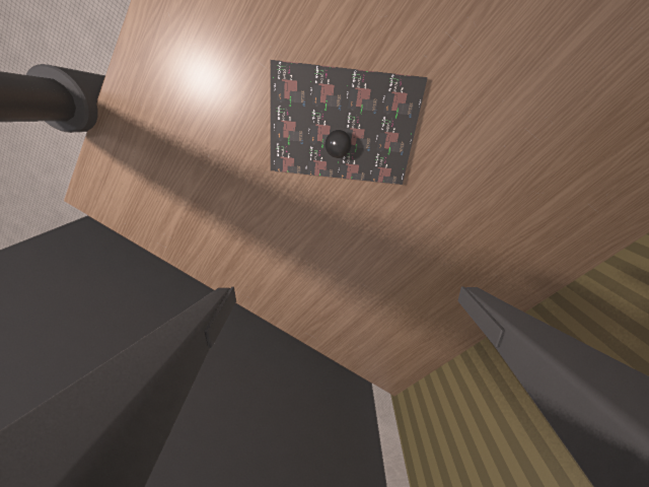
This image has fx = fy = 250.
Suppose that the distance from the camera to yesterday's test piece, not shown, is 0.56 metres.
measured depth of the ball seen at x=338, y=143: 0.361 metres
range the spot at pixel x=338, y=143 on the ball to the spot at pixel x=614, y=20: 0.394 metres
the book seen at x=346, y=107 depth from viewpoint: 0.375 metres
